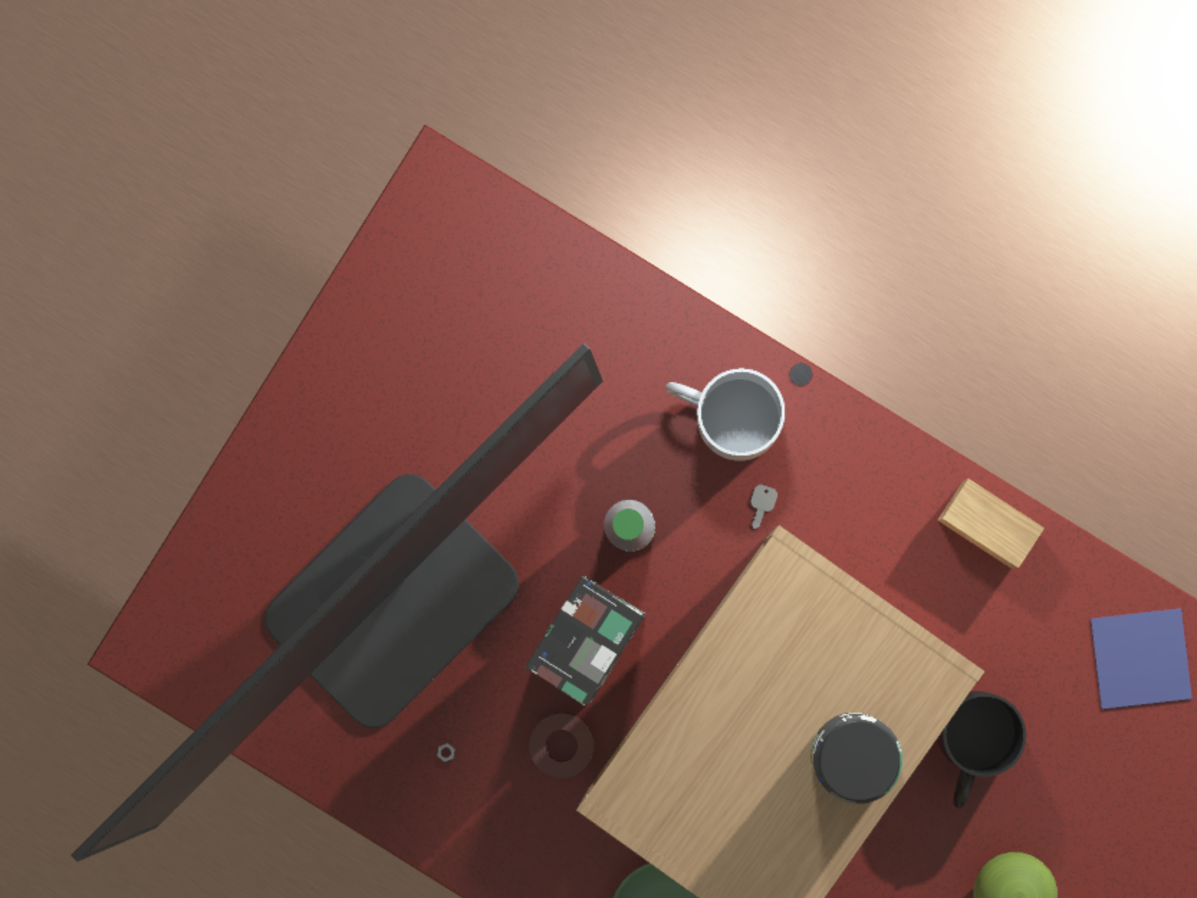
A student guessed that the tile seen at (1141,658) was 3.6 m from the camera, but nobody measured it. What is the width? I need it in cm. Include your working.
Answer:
Depth ≈ 303.7 cm
Opposite edges: (1097, 663), (1186, 653)
Size in the image = √((1186 − 1097)² + (663 − 653)²) = 90 px
Focal length ≈ 3030 px
Physical size = depth × size in the image / focal length = 303.7 × 90 / 3030 = 9.0 cm
